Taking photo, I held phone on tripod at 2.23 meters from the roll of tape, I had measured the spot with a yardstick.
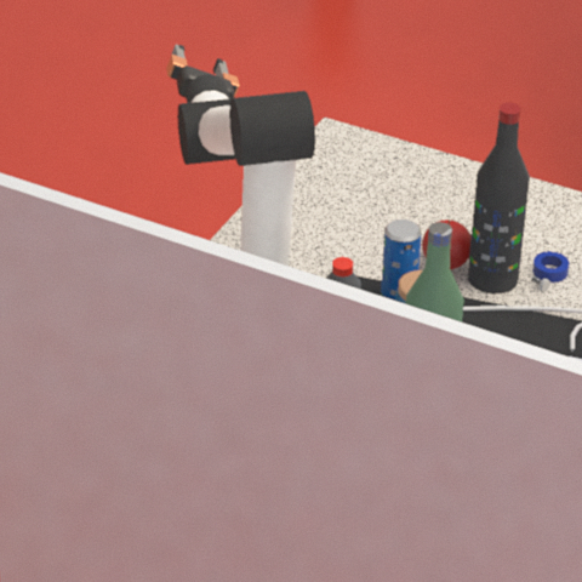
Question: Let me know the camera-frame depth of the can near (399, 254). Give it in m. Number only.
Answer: 2.11

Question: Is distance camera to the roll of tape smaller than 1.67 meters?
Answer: no

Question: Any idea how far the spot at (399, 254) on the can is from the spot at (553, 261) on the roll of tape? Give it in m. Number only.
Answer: 0.22

